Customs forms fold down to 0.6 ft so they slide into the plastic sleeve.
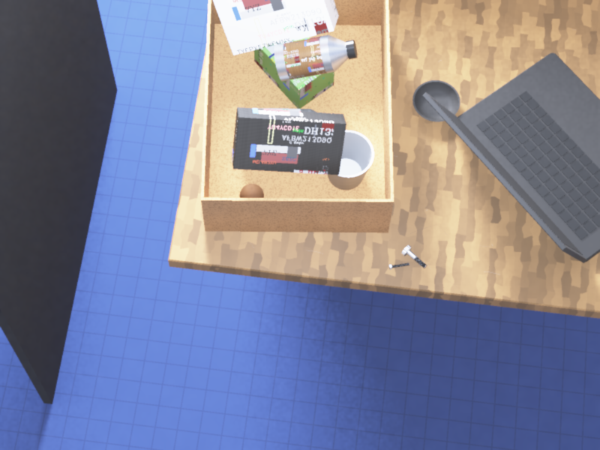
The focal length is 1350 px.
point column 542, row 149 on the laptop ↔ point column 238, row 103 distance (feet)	1.7
